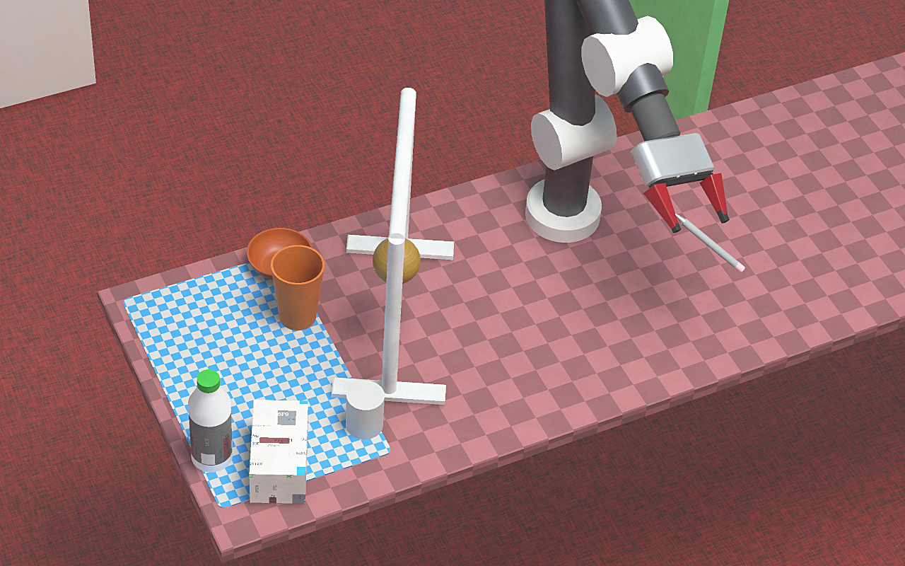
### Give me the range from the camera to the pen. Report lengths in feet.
approx. 9.4ft

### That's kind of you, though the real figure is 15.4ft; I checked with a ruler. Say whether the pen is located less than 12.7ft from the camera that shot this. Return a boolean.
false

